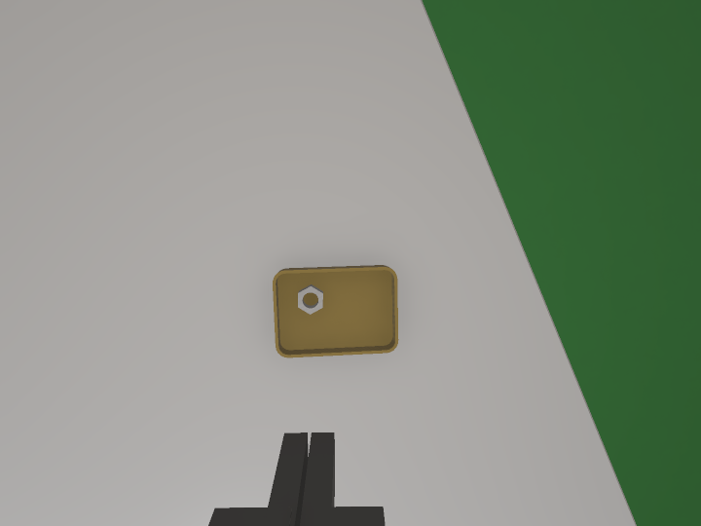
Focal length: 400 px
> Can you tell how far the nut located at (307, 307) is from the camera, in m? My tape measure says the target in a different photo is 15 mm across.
Roughly 0.309 m from the viewpoint.
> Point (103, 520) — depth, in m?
Roughly 0.327 m.
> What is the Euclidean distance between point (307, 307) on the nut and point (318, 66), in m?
Roughly 0.185 m in a straight line.
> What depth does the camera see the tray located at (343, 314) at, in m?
Roughly 0.321 m from the viewpoint.
